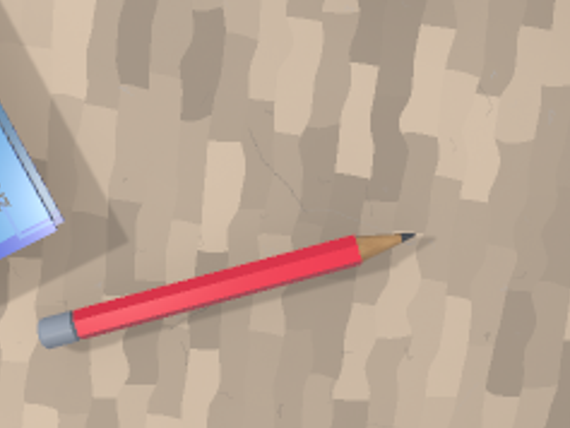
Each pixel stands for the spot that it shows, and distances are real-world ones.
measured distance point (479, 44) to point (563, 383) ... 92 mm
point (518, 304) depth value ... 266 mm
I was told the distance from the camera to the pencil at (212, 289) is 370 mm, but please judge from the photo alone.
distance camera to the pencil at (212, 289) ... 252 mm
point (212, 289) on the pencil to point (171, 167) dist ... 33 mm
